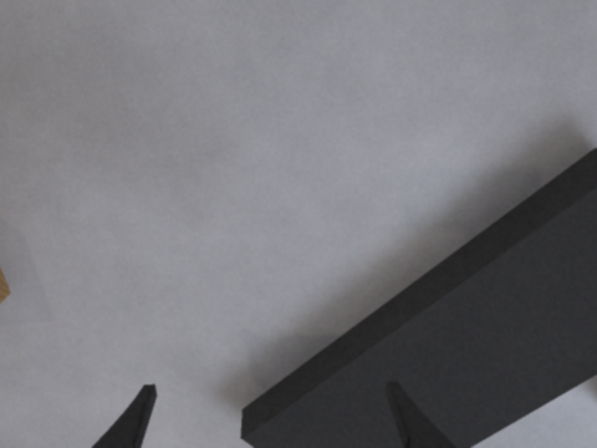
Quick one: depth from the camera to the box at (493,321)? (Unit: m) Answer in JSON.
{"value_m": 0.196}
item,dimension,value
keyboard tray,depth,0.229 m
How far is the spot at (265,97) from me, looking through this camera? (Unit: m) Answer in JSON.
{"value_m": 0.168}
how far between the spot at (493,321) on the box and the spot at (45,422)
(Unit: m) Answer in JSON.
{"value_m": 0.253}
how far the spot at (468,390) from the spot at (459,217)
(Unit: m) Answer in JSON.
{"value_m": 0.09}
